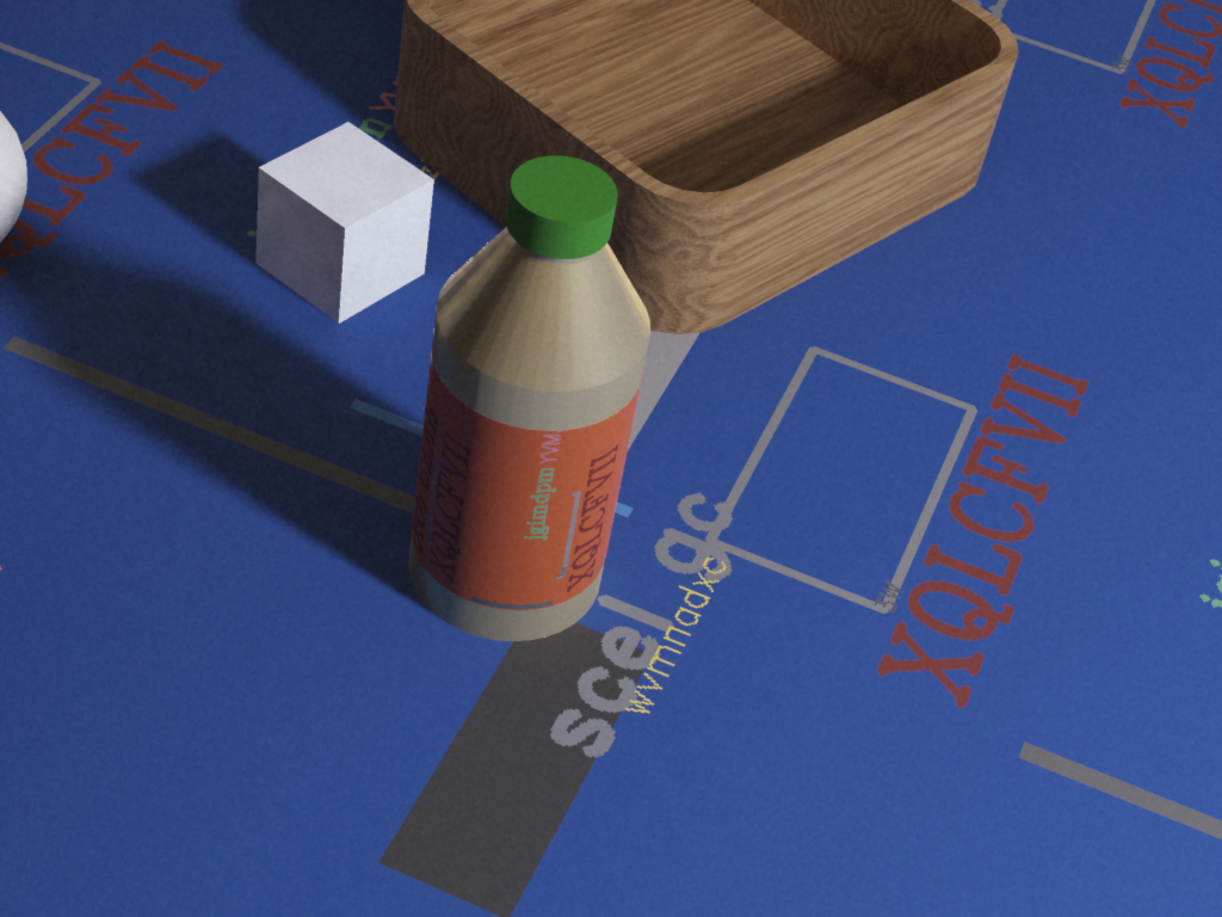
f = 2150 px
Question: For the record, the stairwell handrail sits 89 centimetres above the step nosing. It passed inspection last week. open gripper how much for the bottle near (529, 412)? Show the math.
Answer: Depth ≈ 63.4 cm
Edges: (428, 378), (633, 418)
Size in the image = √((633 − 428)² + (418 − 378)²) = 209 px
Actual size = depth × size in the image ÷ focal length = 63.4 × 209 ÷ 2150 = 6.2 cm
